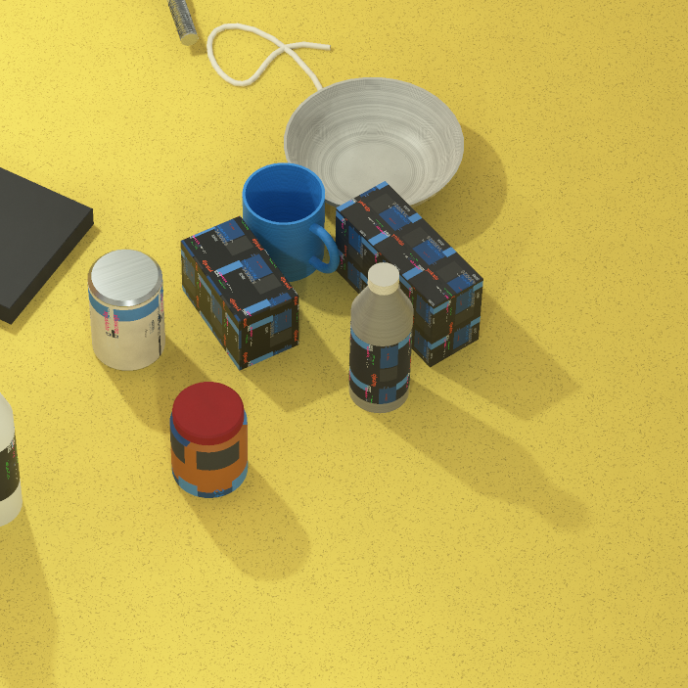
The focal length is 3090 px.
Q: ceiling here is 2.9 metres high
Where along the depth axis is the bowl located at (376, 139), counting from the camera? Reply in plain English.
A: It's 3.29 metres away.
